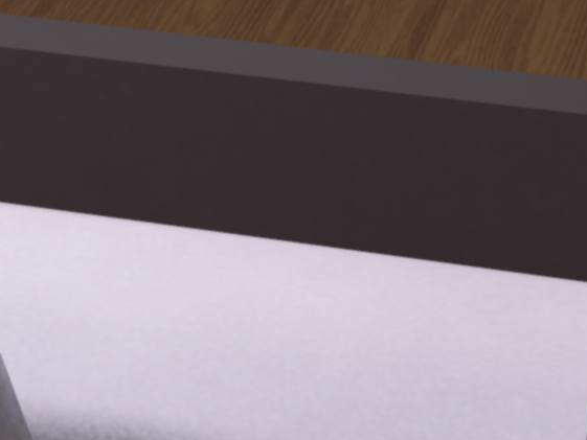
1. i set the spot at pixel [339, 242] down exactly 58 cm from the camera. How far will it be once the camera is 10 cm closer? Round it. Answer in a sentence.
That would be 48 cm.
